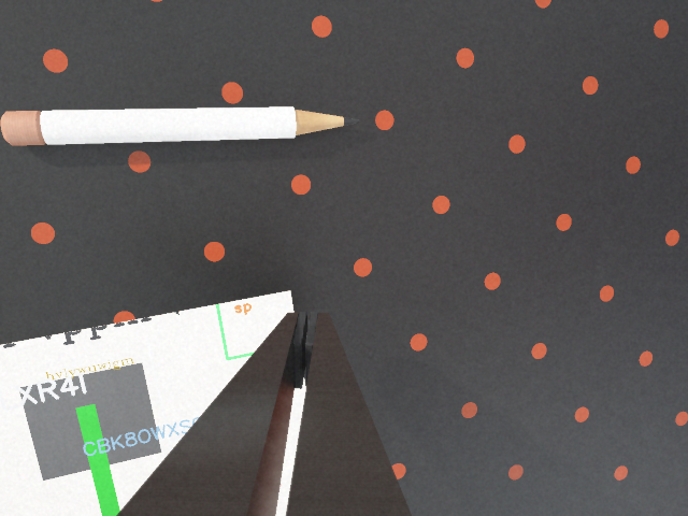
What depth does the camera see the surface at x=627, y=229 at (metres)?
0.183m
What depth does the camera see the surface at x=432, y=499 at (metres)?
0.182m
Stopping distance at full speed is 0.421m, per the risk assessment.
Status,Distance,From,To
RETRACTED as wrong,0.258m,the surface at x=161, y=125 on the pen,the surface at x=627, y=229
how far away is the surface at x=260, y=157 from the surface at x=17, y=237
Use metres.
0.066m
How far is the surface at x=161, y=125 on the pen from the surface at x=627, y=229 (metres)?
0.151m
